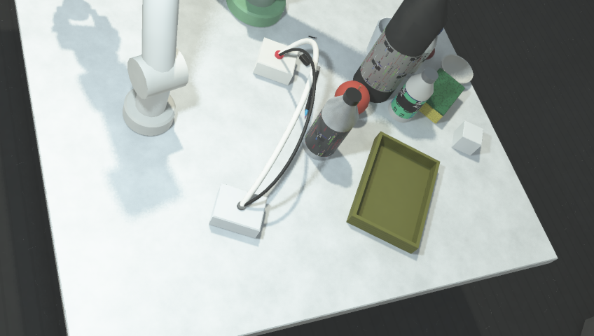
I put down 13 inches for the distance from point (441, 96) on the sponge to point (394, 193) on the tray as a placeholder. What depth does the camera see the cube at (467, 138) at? approximately 50.4 inches
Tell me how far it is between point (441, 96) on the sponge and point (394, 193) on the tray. approximately 10.3 inches
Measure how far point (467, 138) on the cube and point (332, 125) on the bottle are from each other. approximately 13.5 inches
